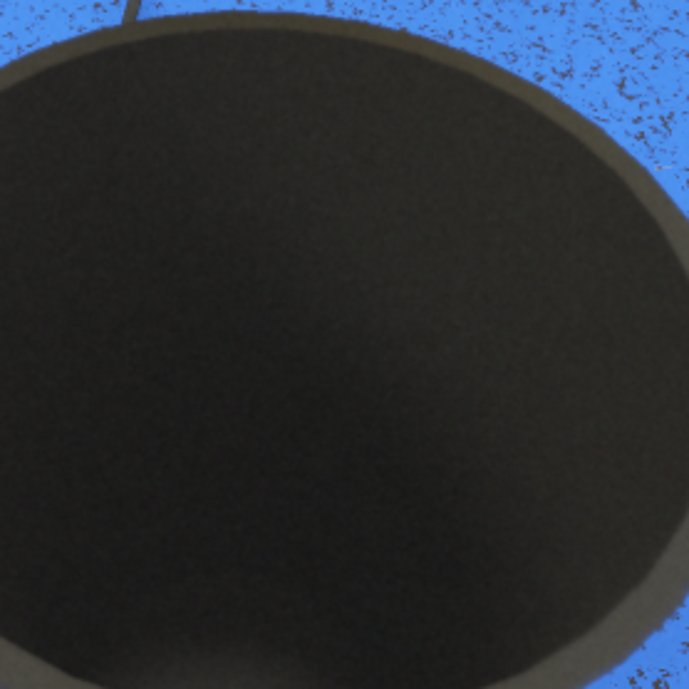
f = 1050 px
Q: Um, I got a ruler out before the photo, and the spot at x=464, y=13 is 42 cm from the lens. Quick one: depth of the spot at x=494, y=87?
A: 15.4 cm
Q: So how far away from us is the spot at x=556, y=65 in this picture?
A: 40.7 cm
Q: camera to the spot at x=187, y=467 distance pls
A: 22.4 cm
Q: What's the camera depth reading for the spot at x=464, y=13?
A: 42 cm
